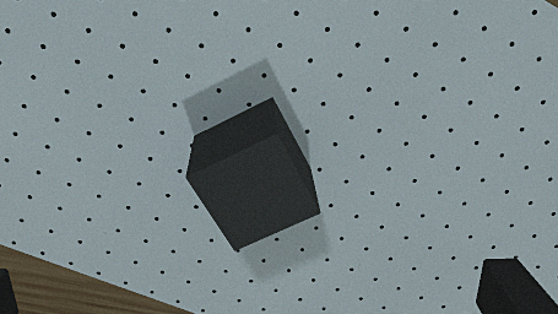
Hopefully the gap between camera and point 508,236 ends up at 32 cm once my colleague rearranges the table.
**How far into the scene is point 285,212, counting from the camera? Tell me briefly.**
Point 285,212 sits about 21 cm away.

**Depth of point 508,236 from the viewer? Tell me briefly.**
Depth: 26.7 cm.

